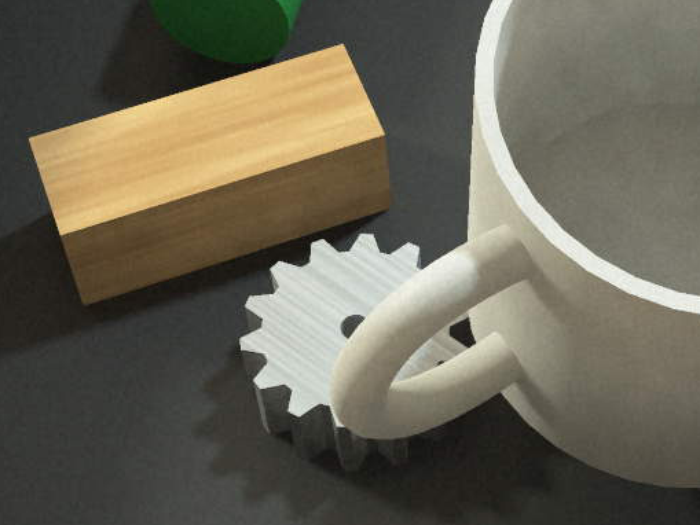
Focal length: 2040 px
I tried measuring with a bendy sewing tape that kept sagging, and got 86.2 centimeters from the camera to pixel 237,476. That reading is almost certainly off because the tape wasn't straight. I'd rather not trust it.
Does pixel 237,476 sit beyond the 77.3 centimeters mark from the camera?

No

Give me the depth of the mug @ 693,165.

About 41.2 centimeters from the camera.

